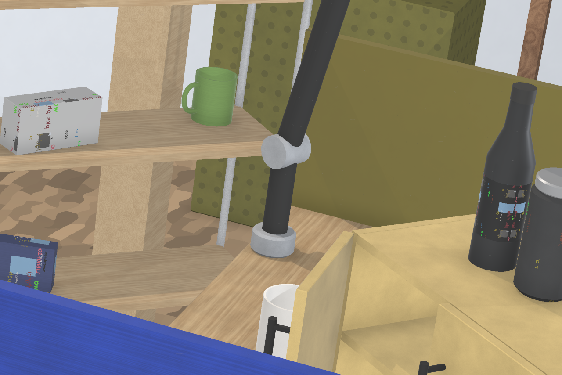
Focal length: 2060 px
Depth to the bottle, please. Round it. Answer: 248 centimeters
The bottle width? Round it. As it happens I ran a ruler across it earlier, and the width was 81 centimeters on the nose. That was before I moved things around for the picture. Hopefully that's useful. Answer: Roughly 6 centimeters. The 81 centimeters figure must have the wrong number or unit.
